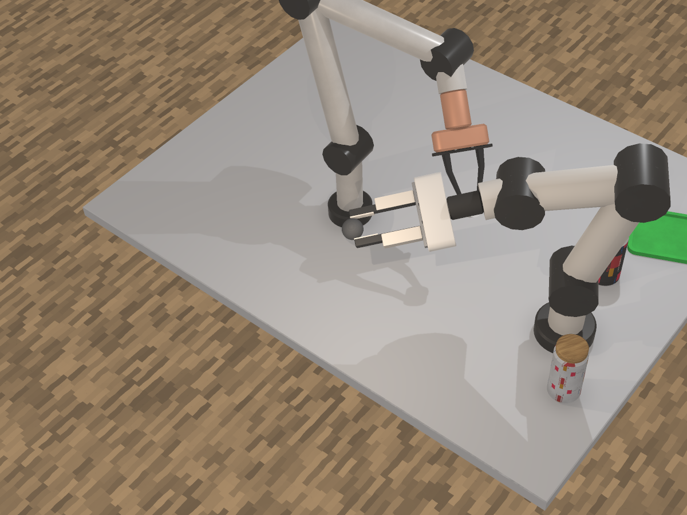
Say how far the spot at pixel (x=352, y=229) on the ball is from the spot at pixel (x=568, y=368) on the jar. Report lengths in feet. 1.5
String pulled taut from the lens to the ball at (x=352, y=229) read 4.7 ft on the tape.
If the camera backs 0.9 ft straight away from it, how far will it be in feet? 5.6
